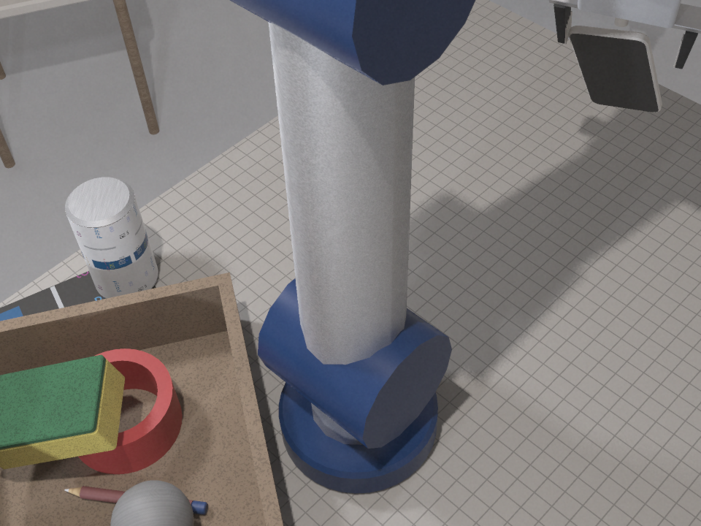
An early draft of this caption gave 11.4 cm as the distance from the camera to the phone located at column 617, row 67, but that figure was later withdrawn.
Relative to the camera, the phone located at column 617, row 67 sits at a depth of 89.3 cm.
